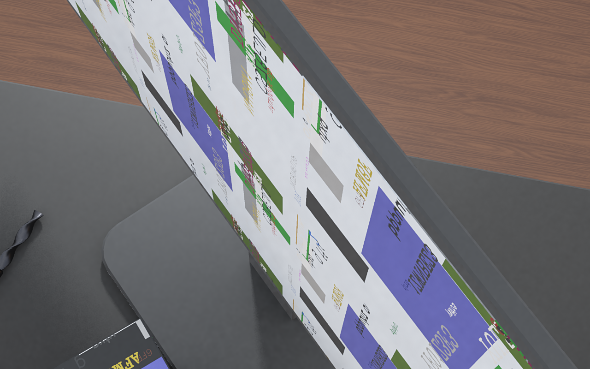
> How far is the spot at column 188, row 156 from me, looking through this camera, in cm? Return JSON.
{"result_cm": 66.9}
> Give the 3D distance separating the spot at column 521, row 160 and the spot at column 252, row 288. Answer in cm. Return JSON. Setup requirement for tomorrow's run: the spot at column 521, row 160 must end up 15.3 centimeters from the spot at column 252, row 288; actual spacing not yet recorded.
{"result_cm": 105.7}
